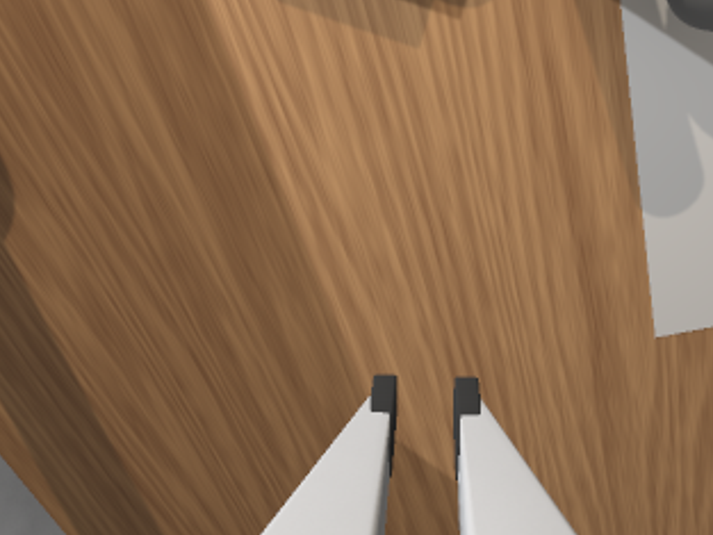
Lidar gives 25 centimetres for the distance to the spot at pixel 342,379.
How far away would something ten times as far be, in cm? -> 250 centimetres
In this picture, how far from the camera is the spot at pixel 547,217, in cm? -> about 20.1 centimetres
